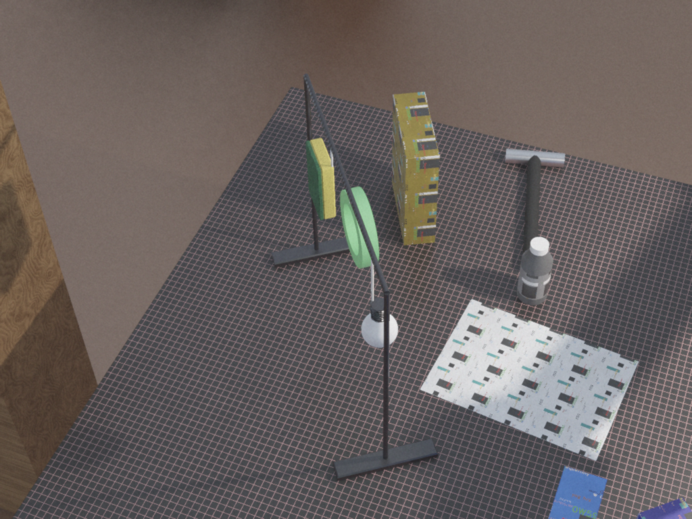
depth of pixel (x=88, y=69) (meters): 3.6
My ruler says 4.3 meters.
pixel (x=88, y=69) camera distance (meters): 4.3
